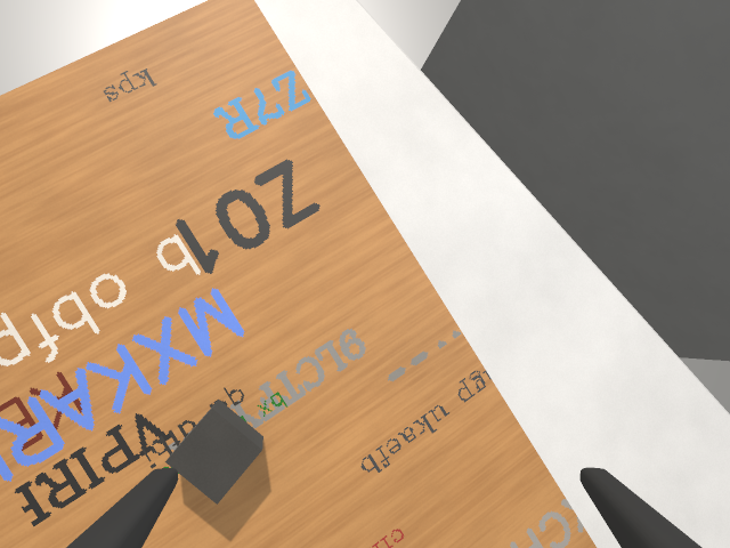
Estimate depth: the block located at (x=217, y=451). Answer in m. About 0.205 m.
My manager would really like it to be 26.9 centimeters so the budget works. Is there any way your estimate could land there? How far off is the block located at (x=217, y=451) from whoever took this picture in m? 0.205 m.
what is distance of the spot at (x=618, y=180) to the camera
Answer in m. That's 0.676 m.
